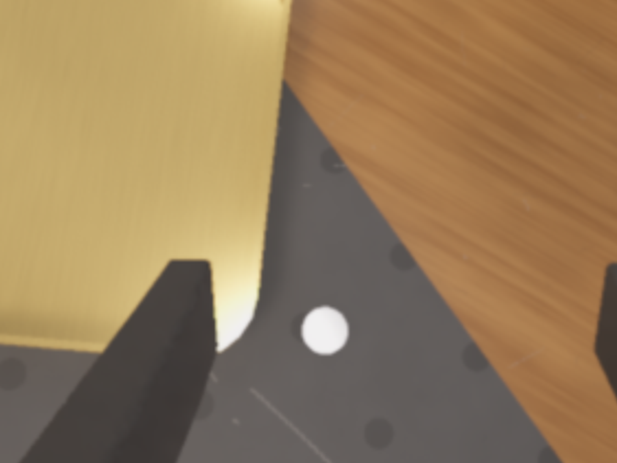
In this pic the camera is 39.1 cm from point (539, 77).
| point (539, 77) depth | 39.1 cm |
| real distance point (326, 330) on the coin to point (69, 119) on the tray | 16 cm |
